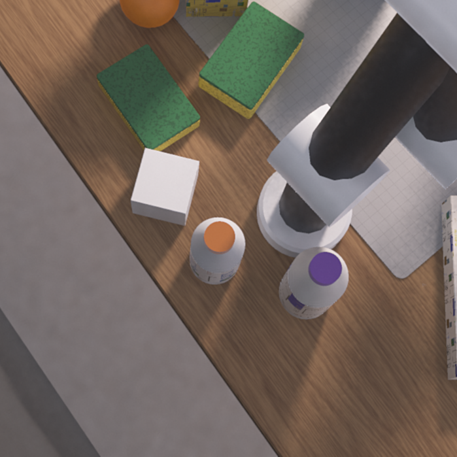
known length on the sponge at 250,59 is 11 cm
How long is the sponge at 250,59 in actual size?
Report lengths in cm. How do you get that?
Actual size ~ 11.0 cm (given)
Answer: 11.0 cm
